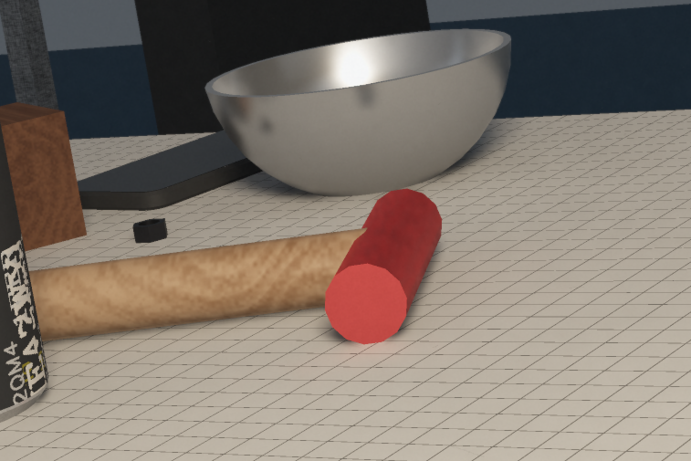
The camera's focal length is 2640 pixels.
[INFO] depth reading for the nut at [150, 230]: 1061 millimetres
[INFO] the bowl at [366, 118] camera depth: 1044 millimetres
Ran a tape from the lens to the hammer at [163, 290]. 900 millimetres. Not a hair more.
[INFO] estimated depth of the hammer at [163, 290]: 900 millimetres
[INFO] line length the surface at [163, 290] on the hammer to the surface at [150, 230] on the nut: 160 millimetres
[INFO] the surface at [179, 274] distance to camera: 900 millimetres
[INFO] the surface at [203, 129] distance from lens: 3394 millimetres
